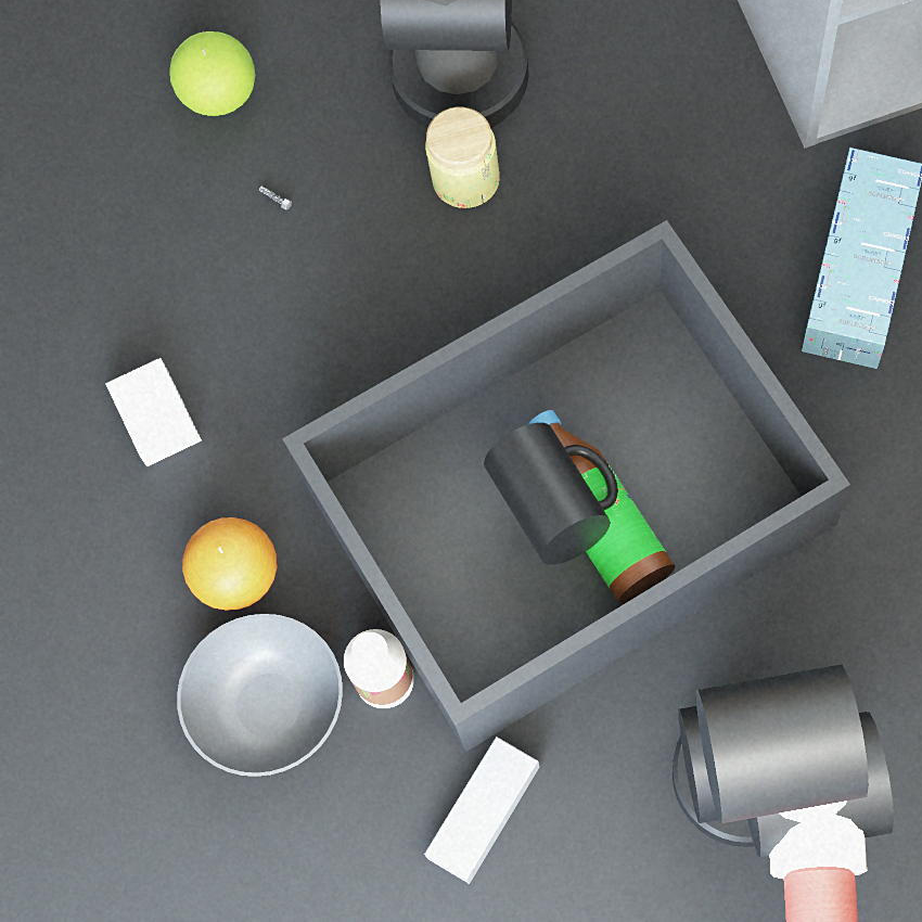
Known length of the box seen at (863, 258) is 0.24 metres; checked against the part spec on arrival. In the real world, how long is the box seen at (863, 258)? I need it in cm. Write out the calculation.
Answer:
Real size ≈ 24.0 cm (from the question)
No estimate is needed, so the answer is 24.0 cm.
